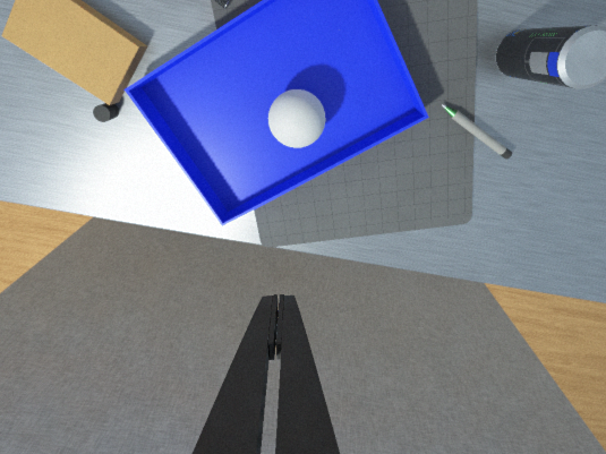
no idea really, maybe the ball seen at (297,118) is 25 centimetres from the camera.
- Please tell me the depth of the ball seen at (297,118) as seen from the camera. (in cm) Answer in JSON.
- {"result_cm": 42.1}
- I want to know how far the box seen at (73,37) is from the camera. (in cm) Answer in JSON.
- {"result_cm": 43}
